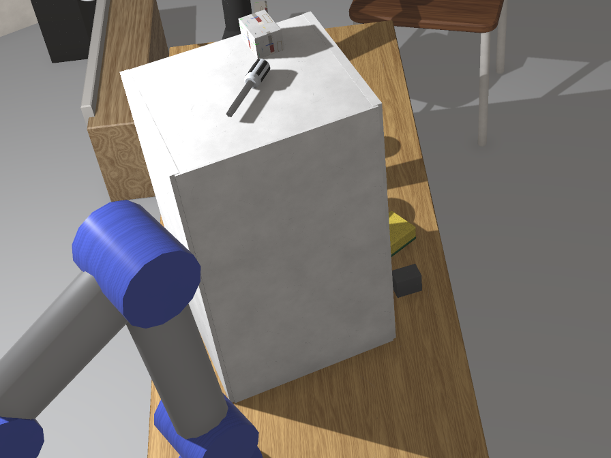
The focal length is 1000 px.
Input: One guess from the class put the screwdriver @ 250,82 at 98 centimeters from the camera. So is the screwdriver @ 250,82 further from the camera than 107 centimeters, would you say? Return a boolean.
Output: True
